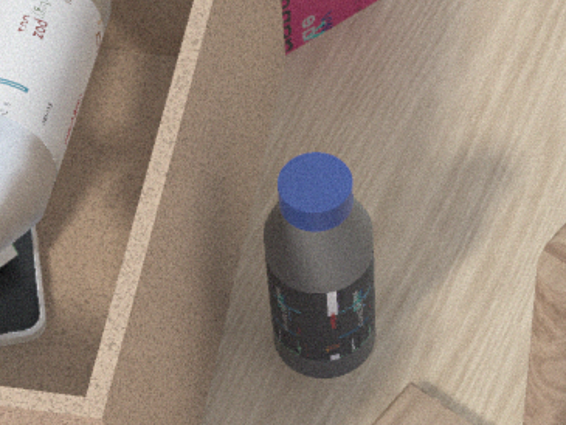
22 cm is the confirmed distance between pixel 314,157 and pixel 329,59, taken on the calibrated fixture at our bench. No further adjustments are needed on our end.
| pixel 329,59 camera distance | 119.6 cm. |
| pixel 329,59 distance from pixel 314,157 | 22 cm. |
